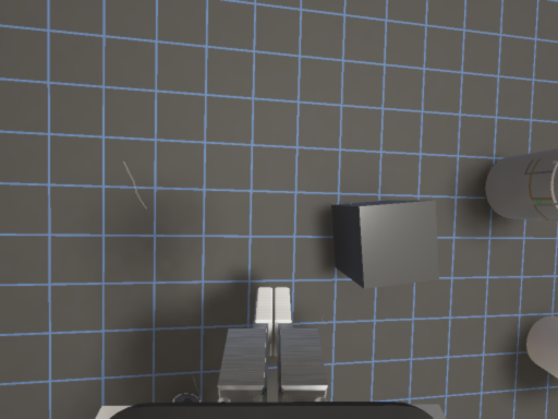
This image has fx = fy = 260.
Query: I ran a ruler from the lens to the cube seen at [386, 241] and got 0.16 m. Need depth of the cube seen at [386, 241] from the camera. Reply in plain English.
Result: That's 0.16 m.
